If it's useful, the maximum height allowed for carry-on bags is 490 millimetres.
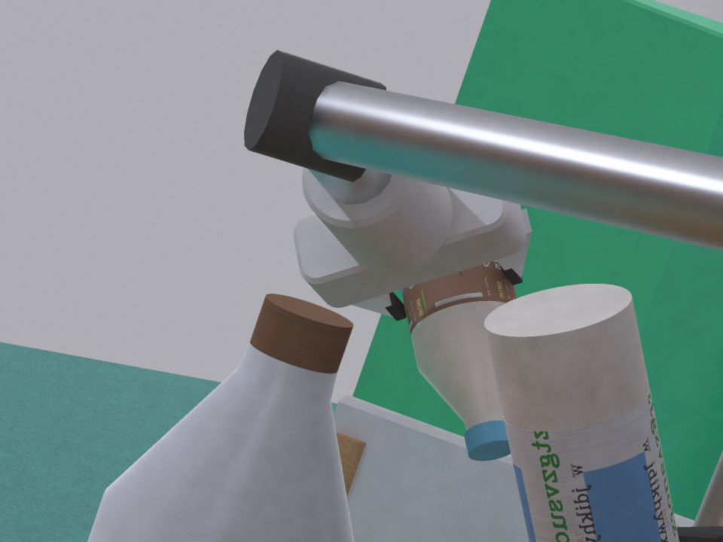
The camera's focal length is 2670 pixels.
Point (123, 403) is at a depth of 5728 millimetres.
